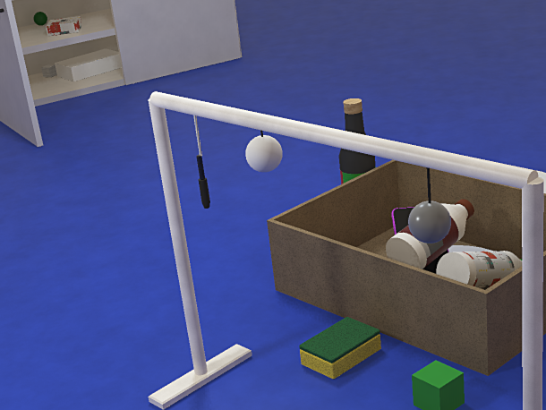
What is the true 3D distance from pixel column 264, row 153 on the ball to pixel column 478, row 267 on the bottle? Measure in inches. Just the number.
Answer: 16.4
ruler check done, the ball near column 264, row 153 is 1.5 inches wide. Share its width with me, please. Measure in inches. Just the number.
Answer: 1.5
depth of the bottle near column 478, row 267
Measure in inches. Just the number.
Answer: 52.2
